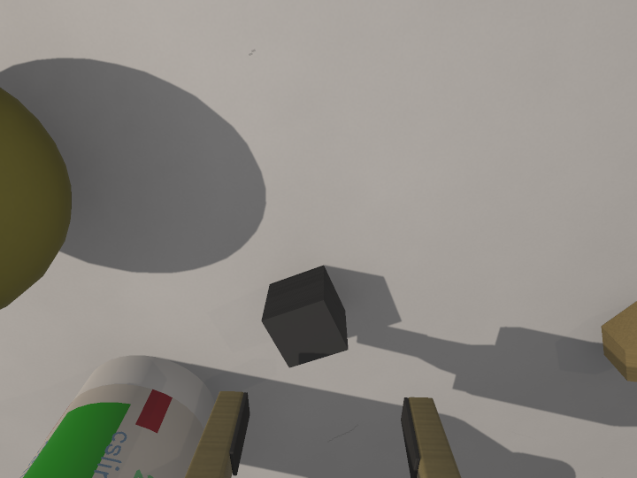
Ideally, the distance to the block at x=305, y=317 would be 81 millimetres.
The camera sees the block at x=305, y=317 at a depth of 124 millimetres.
